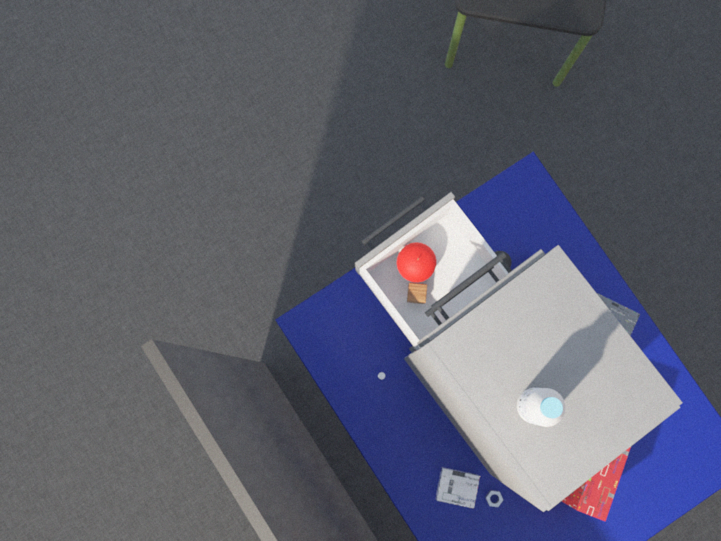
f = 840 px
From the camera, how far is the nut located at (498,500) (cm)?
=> About 181.5 cm.
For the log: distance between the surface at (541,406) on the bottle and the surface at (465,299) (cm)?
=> About 55.7 cm.
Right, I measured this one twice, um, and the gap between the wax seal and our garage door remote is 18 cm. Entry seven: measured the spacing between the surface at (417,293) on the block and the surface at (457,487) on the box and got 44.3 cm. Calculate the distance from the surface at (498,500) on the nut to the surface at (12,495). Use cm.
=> About 172 cm.
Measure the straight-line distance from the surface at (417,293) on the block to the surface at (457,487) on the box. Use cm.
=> 44.3 cm.
